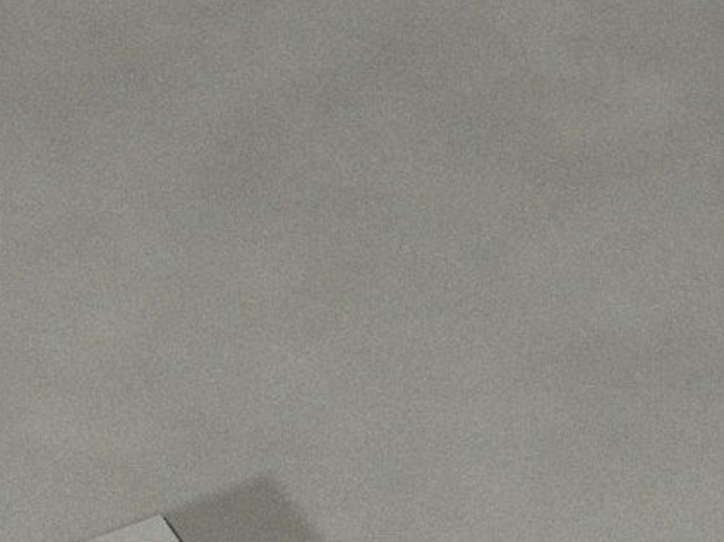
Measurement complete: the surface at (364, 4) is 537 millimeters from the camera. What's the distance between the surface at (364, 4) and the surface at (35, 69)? Straight line: 69 millimeters.
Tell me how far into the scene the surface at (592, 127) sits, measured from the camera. The camera is 506 millimeters from the surface at (592, 127).
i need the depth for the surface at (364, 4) It's 537 millimeters away.
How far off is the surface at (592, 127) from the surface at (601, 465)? It comes to 93 millimeters.
